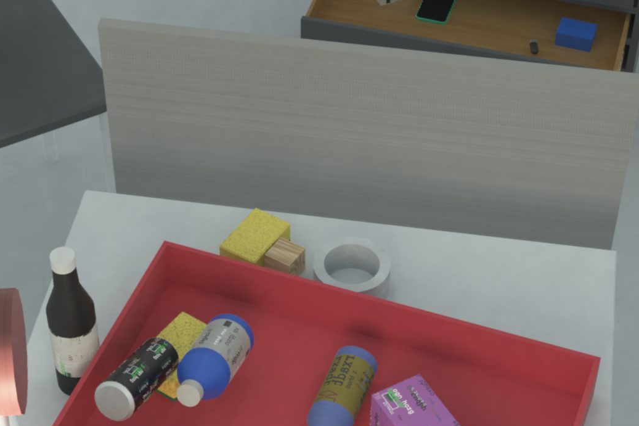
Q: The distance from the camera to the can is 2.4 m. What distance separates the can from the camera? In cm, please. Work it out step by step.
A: Distance from the camera ≈ 240.0 cm (from the question)
Answer: 240.0 cm
